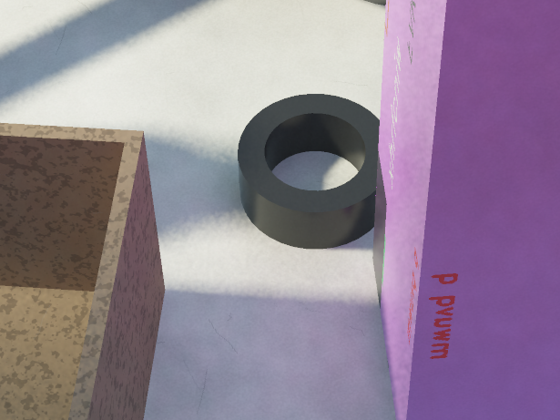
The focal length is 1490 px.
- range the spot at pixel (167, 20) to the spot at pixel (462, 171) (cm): 23.4
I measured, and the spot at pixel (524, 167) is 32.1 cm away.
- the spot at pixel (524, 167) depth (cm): 32.1
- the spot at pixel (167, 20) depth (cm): 53.3
